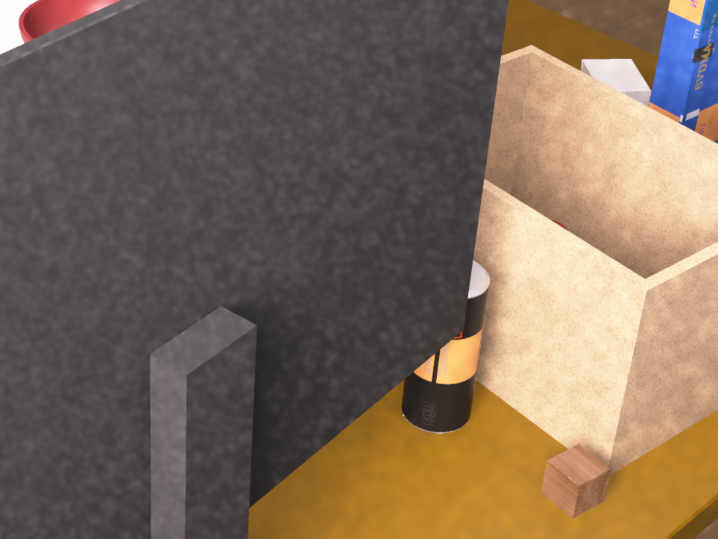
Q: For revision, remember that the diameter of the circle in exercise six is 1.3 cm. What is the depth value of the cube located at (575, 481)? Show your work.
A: Actual size ≈ 5.1 cm
Edges: (549, 458), (601, 502)
Size in the image = √((601 − 549)² + (502 − 458)²) = 68 px
Focal length ≈ 1530 px
Distance from the camera = focal length × actual size / size in the image = 1530 × 5.1 / 68 = 114.7 cm
